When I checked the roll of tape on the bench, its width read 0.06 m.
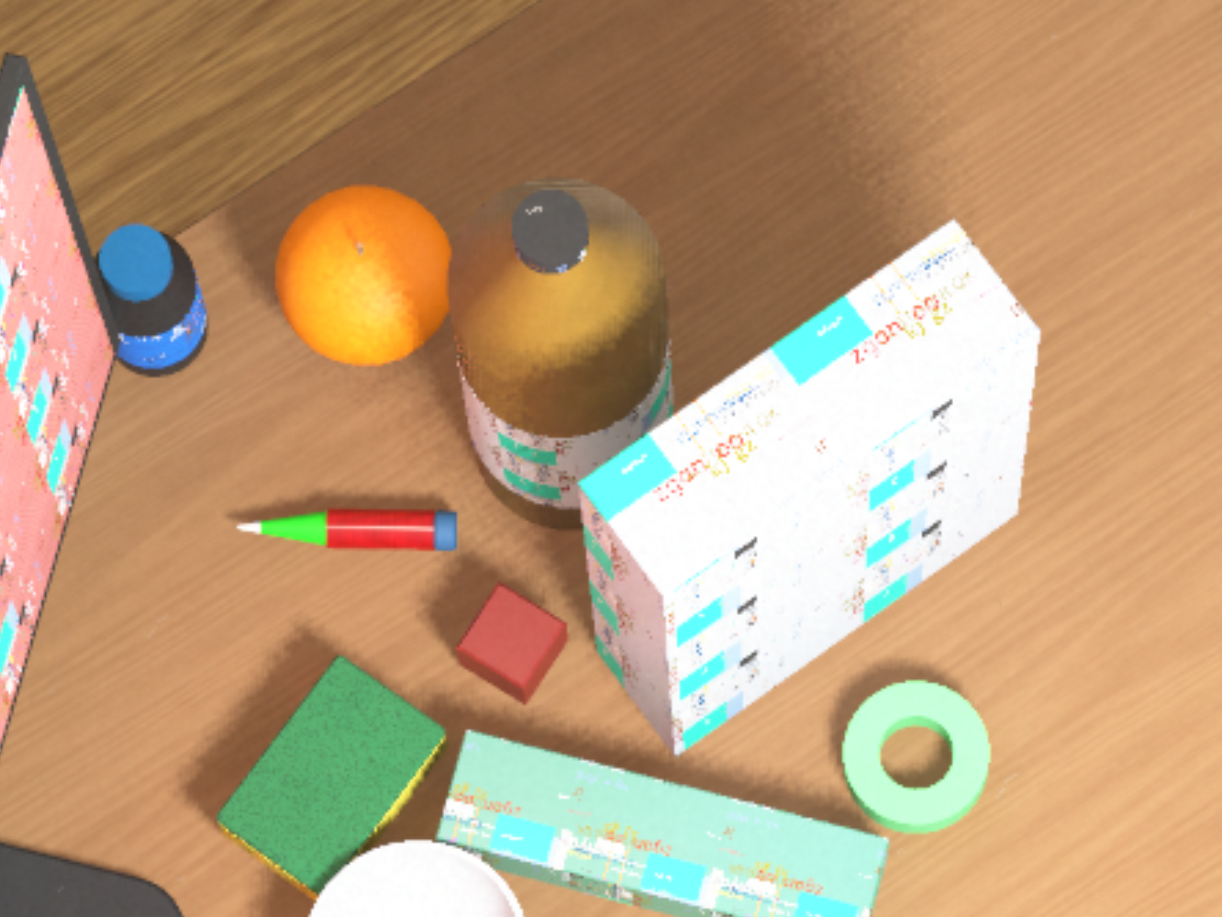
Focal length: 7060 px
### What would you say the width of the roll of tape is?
0.06 m wide.

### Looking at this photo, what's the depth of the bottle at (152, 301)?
The depth is 2.95 m.

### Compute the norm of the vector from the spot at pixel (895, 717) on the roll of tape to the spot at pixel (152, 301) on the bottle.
It comes to 0.36 m.

